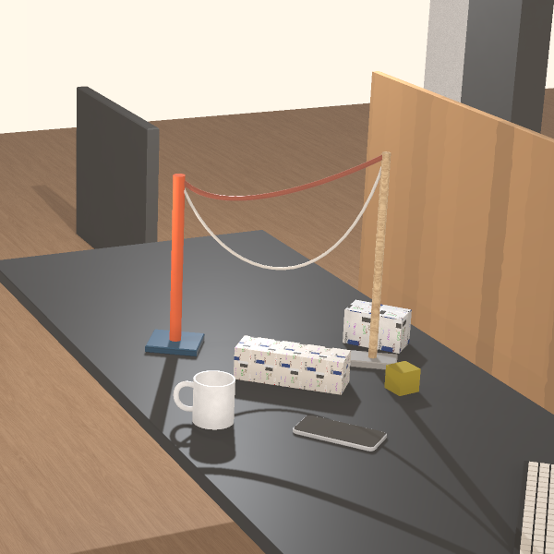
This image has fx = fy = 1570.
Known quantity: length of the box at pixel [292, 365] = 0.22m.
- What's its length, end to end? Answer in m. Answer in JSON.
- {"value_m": 0.22}
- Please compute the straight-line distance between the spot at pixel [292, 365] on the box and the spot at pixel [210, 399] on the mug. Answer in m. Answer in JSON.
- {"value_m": 0.25}
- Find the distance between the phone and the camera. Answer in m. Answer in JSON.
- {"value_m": 2.76}
